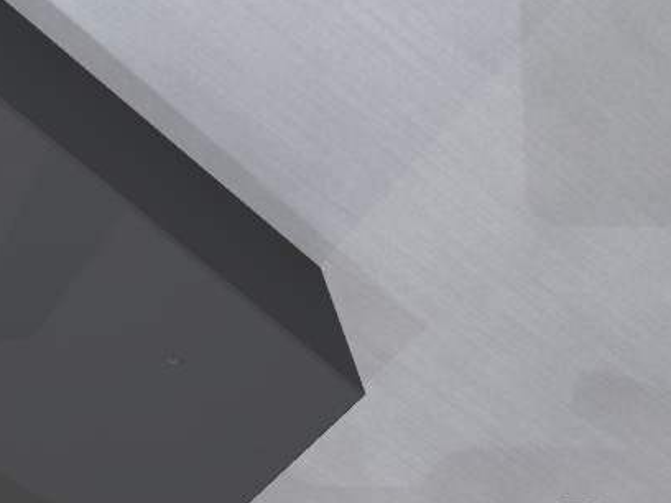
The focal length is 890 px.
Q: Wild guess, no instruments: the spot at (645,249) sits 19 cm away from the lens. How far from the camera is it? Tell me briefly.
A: About 15.4 cm from the camera.
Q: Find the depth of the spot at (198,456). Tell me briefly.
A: 11 cm, roughly.
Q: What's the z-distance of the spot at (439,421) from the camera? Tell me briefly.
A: The camera is 16.1 cm from the spot at (439,421).
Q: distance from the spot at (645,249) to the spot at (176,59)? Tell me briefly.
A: approx 8.3 cm
